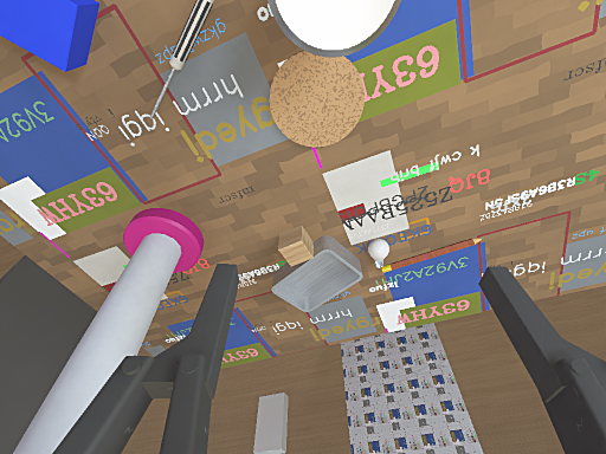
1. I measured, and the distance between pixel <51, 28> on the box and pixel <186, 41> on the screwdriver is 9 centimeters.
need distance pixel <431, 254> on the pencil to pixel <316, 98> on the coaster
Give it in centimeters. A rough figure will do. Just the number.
23
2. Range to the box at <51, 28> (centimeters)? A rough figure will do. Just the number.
22
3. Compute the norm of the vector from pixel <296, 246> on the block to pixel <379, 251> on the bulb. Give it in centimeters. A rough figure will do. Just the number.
10
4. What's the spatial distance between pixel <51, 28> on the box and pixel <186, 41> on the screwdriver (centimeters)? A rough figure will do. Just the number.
9
